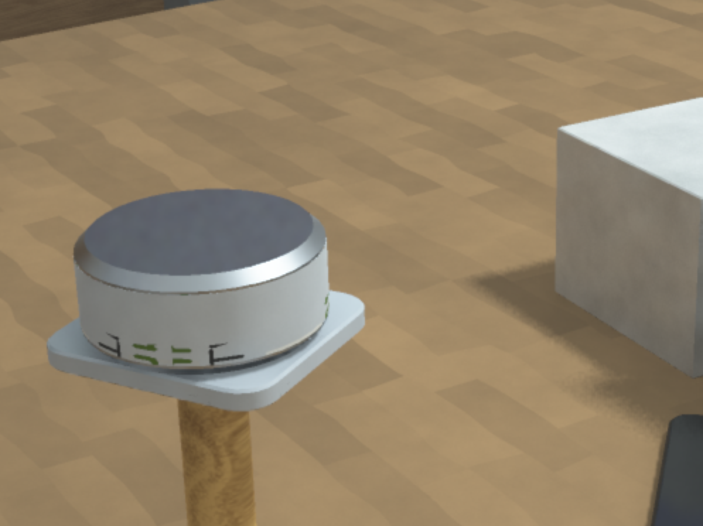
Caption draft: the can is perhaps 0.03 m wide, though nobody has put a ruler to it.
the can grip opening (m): 0.083
